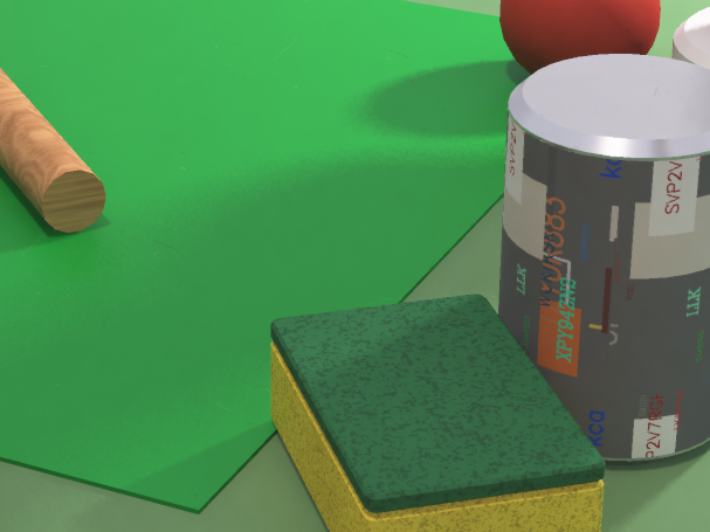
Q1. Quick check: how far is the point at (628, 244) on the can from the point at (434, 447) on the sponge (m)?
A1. My estimate is 0.086m.

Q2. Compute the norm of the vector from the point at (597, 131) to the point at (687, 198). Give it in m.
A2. Straight line: 0.033m.

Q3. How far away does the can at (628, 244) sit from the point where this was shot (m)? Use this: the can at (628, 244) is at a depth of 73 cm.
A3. It's 0.73m away.

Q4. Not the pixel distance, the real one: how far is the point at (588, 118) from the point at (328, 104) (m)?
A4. It comes to 0.294m.

